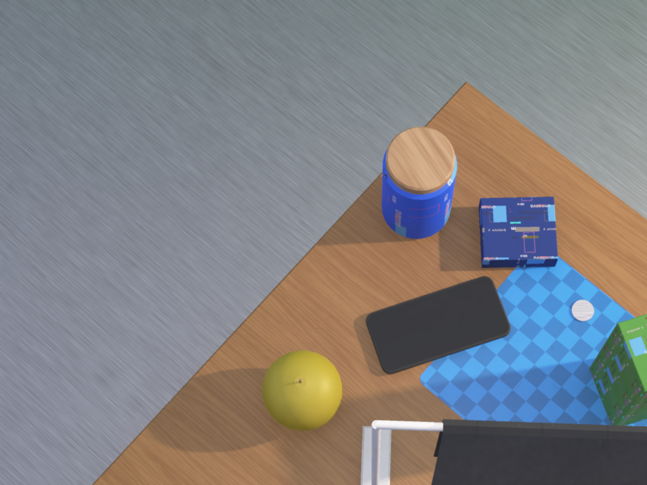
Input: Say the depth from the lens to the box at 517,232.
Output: 1.5m
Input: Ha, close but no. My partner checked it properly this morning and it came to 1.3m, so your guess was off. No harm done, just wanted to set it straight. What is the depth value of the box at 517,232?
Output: 1.3m
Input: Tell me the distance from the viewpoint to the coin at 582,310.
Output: 1.3m
